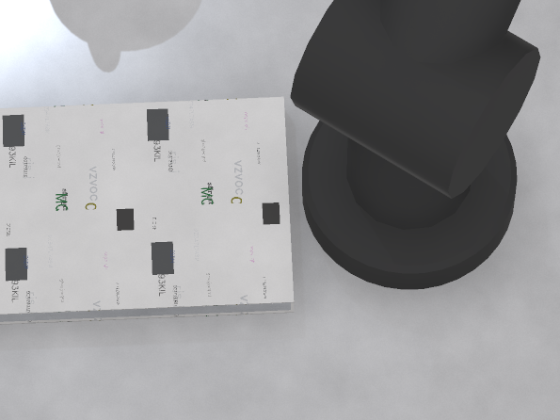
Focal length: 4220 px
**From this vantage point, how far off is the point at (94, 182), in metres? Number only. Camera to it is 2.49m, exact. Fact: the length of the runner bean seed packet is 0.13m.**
2.49

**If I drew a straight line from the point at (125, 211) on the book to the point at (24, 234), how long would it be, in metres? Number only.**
0.06

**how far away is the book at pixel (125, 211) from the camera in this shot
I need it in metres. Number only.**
2.48

